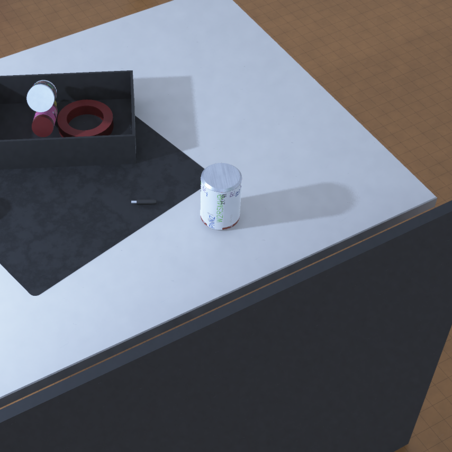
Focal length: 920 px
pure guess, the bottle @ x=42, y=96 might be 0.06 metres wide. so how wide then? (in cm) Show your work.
Distance ≈ 176.2 cm
Edge pixels: (30, 89), (53, 102)
Size in pixels = √((53 − 30)² + (102 − 89)²) = 26 px
Real size = distance × size in pixels ÷ focal length = 176.2 × 26 ÷ 920 = 5.0 cm
